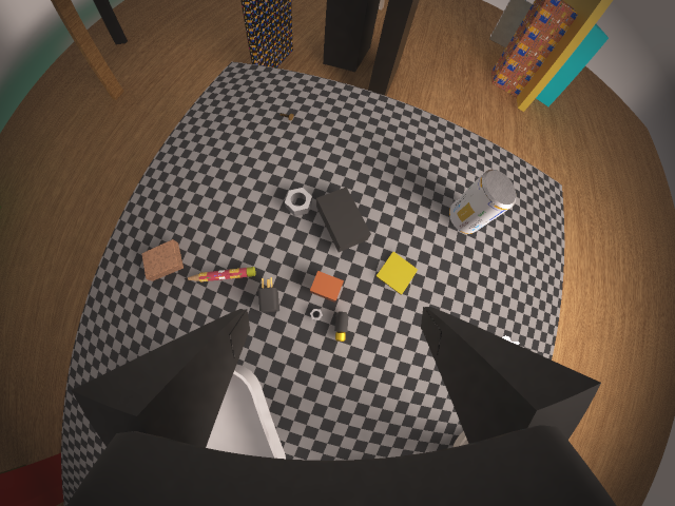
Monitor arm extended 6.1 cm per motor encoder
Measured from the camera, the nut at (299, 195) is 43.6 cm away.
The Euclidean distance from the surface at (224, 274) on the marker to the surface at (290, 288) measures 10.4 cm.
